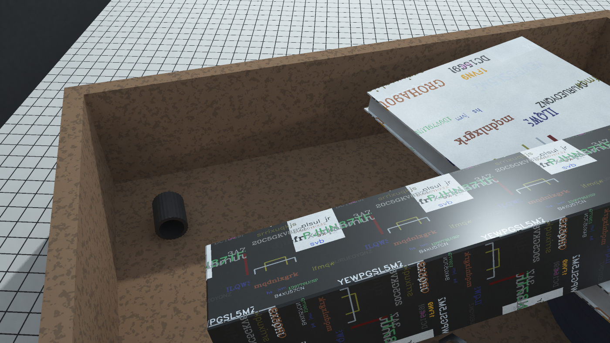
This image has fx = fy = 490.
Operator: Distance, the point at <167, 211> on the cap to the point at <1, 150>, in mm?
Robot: 169 mm
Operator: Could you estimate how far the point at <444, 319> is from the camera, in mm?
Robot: 185 mm
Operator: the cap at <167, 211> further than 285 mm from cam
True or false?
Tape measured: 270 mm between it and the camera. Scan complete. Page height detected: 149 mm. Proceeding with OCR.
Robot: false
